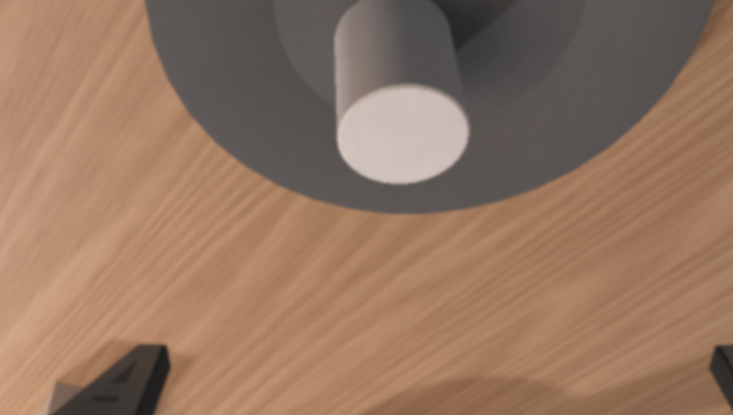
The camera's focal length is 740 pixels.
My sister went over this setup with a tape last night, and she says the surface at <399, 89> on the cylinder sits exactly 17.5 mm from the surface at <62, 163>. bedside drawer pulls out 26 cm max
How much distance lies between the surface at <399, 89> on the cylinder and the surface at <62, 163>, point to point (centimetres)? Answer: It looks closer to 17.5 cm, so I'd double-check that 17.5 mm.
